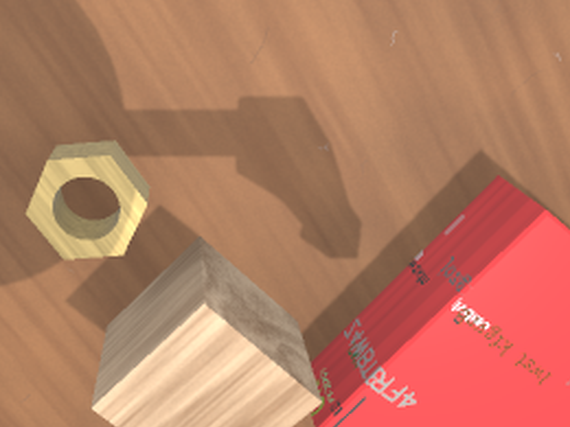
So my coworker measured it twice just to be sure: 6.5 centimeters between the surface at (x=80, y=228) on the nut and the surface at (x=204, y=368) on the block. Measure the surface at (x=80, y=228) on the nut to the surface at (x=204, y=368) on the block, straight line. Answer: I get 6.5 centimeters.
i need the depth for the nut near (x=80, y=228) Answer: 22.5 centimeters from the camera.
